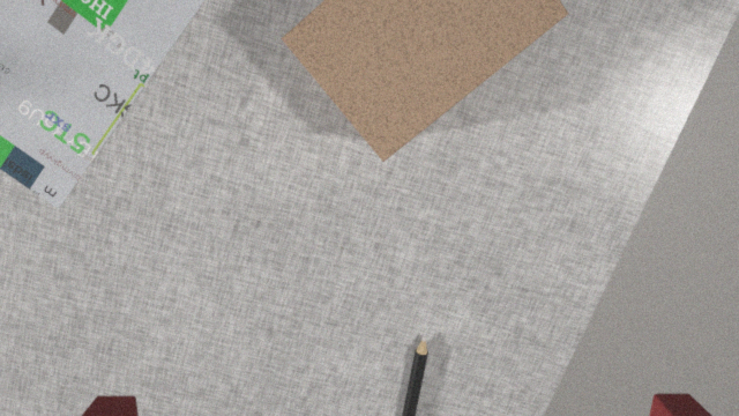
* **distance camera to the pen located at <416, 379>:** 44.3 cm.
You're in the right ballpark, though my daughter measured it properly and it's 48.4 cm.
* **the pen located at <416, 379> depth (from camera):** 48.4 cm.
